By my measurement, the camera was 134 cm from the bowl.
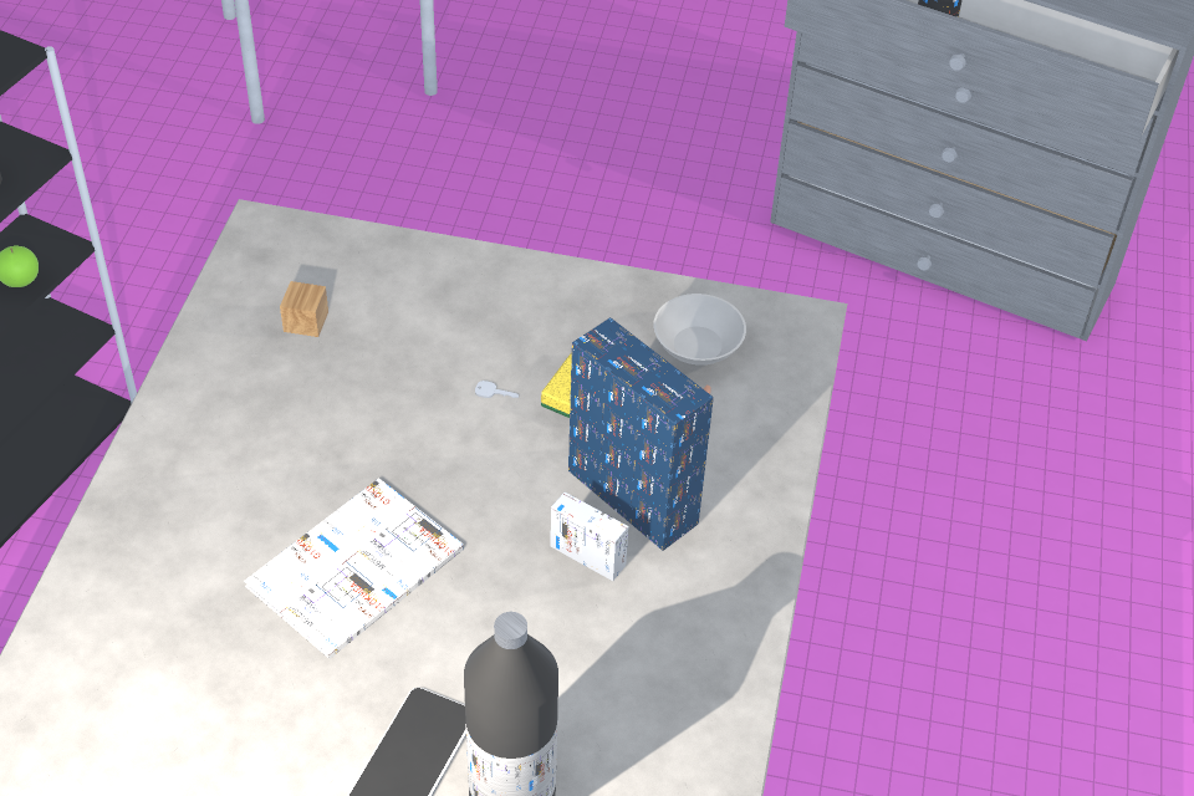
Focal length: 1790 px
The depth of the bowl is 134 cm.
